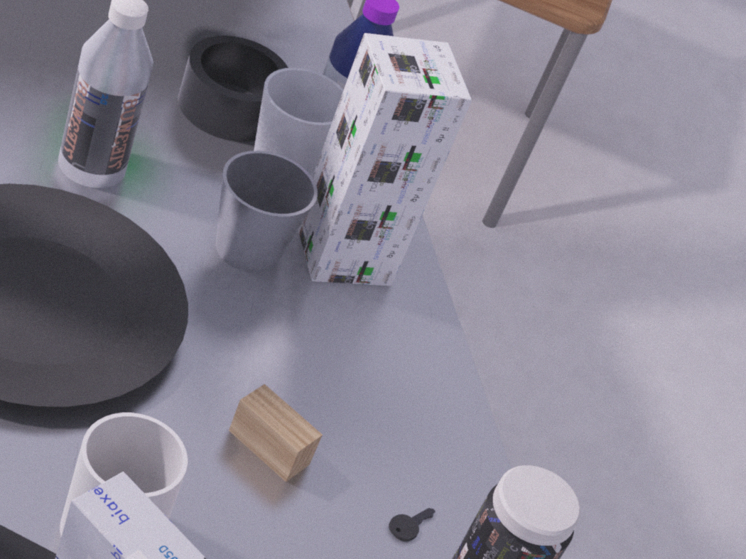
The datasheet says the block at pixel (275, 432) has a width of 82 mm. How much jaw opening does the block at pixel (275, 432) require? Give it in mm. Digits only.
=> 82
